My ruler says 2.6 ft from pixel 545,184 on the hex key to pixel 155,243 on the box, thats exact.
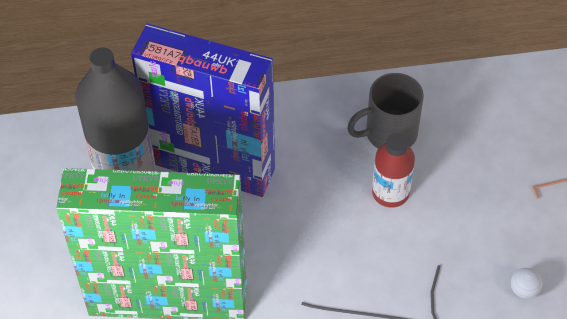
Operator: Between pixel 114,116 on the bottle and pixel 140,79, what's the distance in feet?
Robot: Approximately 0.4 ft
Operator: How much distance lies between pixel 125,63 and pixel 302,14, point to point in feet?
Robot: Approximately 1.9 ft
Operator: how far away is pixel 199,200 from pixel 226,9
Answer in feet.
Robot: Approximately 7 ft
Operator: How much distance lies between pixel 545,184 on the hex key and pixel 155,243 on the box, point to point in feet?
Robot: 2.6 ft
